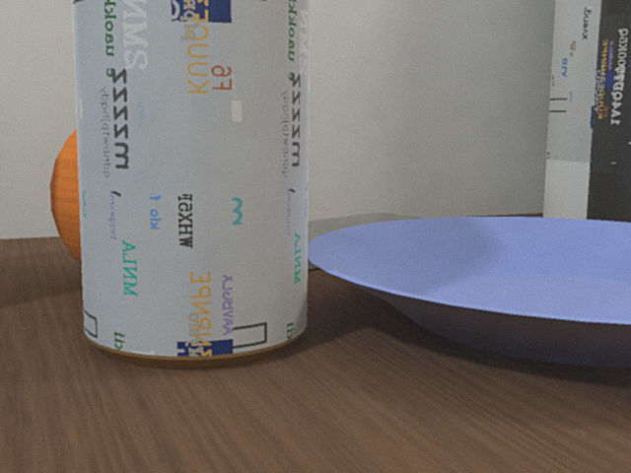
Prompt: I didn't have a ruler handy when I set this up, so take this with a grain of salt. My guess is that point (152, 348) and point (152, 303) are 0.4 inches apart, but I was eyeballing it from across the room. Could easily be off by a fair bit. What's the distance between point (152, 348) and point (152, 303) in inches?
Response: 0.5

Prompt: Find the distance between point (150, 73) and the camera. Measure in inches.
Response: 7.6

